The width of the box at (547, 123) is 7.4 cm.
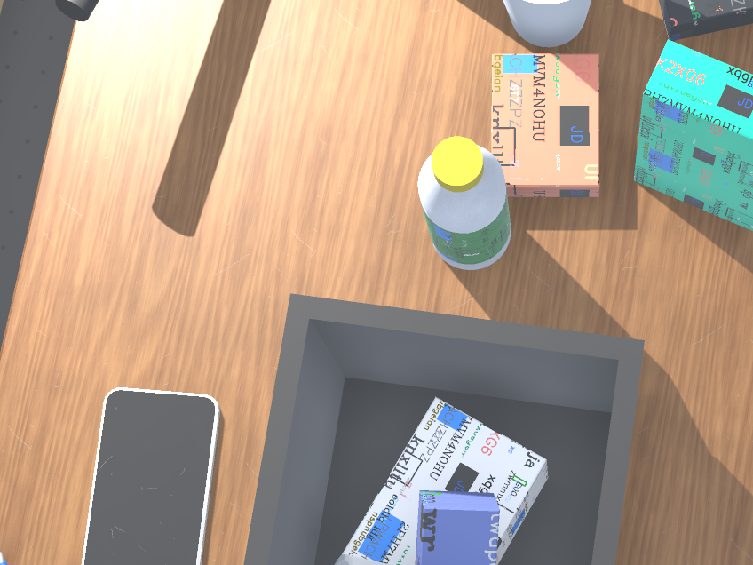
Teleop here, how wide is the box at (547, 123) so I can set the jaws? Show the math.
Physical size ≈ 7.4 cm (your figure)
No estimate is needed, so the answer is 7.4 cm.
